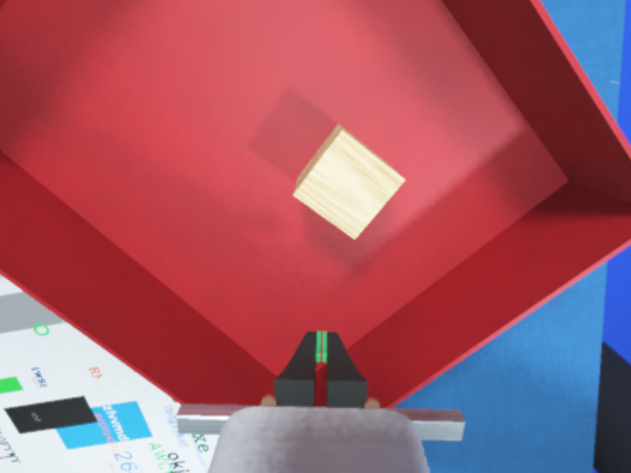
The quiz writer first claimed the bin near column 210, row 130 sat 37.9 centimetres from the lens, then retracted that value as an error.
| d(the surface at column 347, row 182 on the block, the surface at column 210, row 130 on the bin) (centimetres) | 8 |
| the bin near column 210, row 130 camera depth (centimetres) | 19 |
